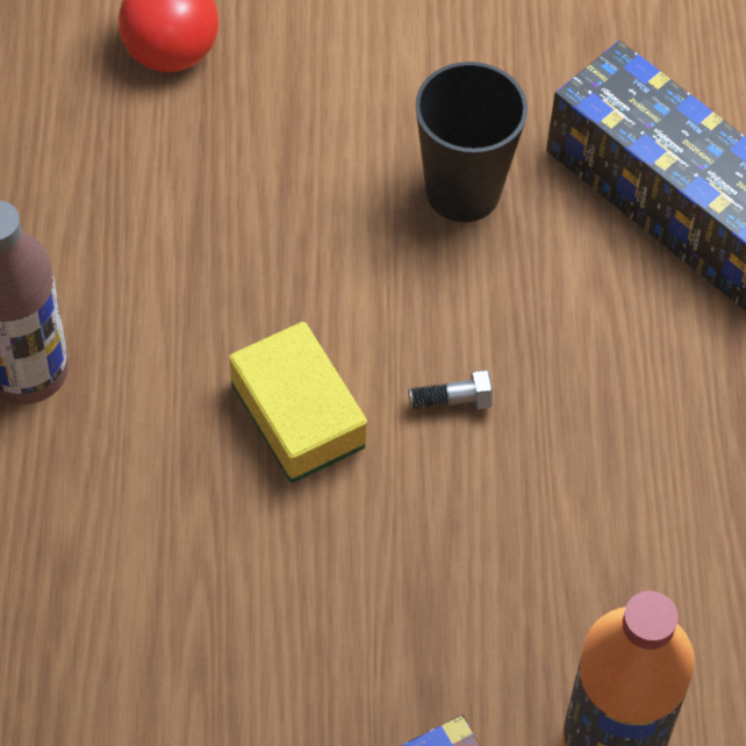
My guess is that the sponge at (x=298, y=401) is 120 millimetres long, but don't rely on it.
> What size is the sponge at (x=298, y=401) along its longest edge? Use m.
The overall length of the sponge at (x=298, y=401) works out to 0.1 m.
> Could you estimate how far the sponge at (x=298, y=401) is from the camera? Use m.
The z-distance from the camera to the sponge at (x=298, y=401) is 1.53 m.
